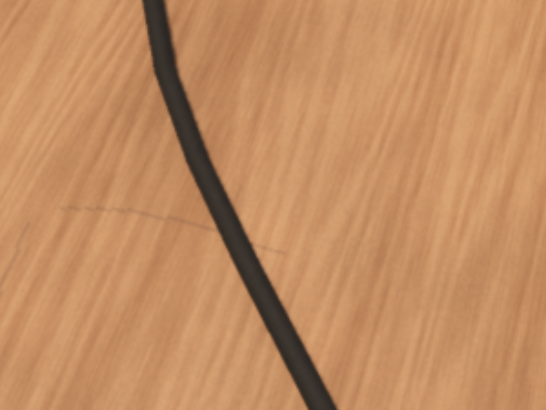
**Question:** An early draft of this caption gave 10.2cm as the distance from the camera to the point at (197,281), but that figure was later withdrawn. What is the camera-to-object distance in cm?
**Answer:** It's about 14.8 cm away.

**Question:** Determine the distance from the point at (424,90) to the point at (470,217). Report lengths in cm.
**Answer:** Just about 3.2 cm.

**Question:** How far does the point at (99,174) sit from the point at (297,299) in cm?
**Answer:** Just about 4.7 cm.

